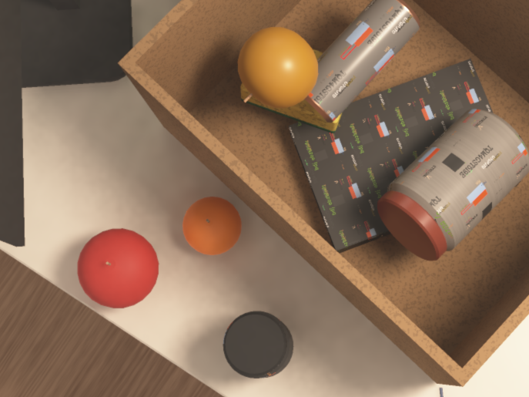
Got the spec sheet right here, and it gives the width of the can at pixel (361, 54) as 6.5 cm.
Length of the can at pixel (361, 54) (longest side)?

17.2 cm

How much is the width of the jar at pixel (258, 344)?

8.5 cm

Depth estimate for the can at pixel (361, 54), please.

118.4 cm

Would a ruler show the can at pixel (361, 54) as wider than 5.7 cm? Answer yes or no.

yes

